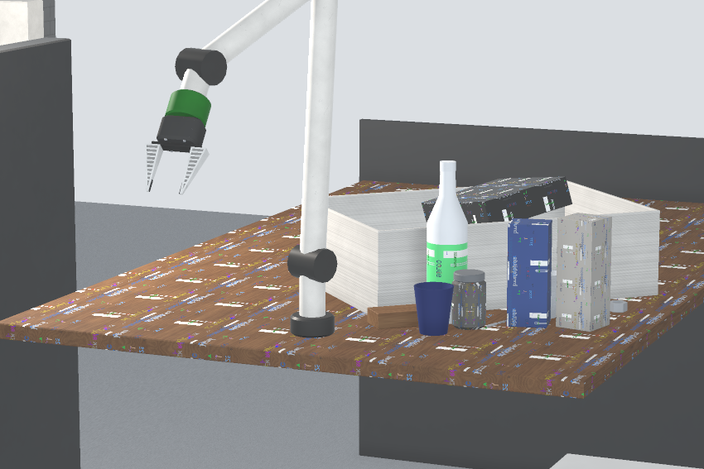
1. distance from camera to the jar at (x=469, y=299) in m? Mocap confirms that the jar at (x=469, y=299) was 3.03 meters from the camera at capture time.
3.03 meters.
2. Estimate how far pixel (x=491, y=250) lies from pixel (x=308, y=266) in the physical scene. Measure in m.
0.31 meters.
